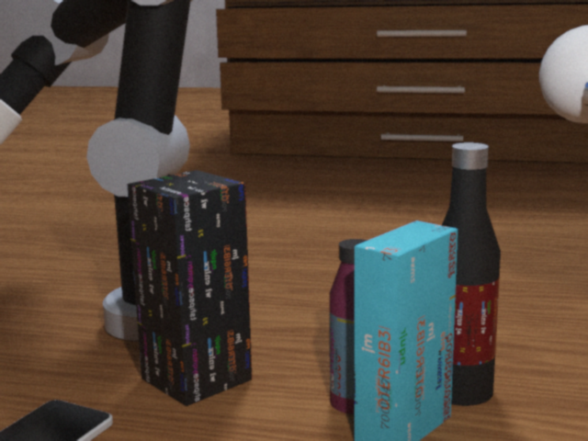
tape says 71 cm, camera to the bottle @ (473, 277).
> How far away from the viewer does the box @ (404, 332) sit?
Around 64 cm.
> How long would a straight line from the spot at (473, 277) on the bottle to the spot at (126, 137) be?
Around 36 cm.
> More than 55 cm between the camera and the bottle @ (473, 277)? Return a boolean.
True
